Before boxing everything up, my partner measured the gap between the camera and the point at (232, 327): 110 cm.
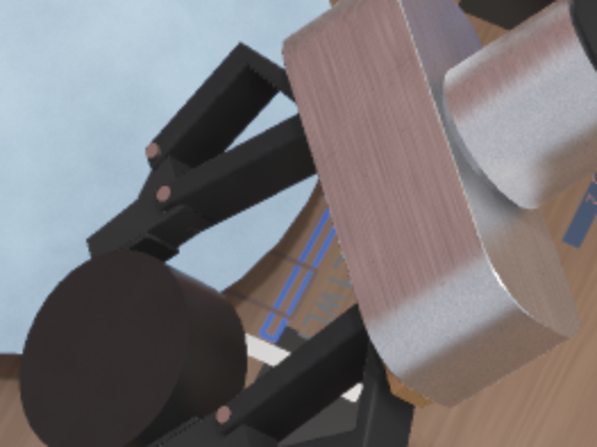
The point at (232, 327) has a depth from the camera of 110 cm.
